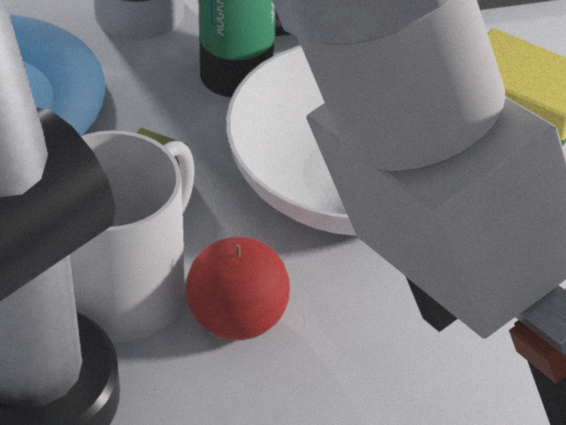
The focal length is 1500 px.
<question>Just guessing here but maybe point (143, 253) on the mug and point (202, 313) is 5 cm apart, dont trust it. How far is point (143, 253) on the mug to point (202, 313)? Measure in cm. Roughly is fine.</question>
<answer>6 cm</answer>
